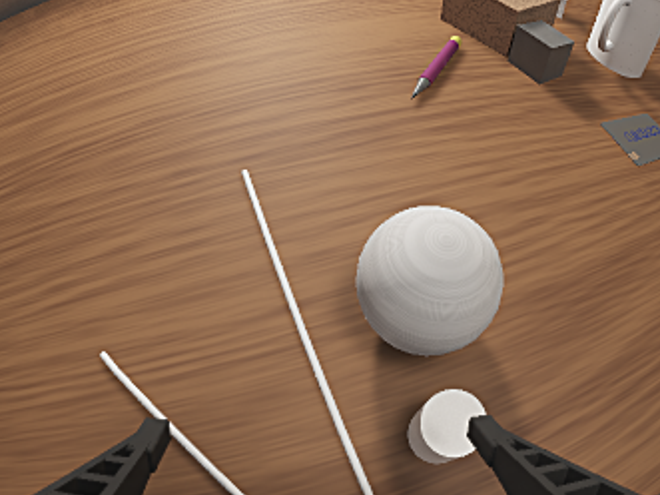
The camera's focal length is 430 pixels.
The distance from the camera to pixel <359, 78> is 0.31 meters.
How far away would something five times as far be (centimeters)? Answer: 155 cm
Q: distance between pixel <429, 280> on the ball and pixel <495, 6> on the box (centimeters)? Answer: About 29.2 cm
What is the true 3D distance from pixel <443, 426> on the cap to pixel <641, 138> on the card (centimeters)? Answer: About 29.8 cm
